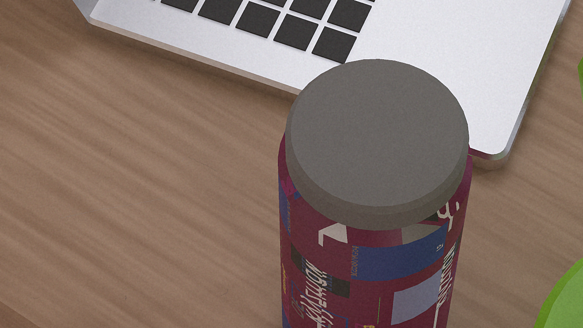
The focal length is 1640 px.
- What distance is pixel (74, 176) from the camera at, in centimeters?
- approximately 72.9 cm
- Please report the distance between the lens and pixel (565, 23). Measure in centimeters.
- approximately 77 cm
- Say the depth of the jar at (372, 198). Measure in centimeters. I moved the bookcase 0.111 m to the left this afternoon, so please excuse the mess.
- approximately 54.8 cm
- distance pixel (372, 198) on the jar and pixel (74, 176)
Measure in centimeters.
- approximately 21.9 cm
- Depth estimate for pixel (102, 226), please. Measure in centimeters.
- approximately 71.5 cm
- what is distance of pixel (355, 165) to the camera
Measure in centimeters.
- approximately 55.4 cm
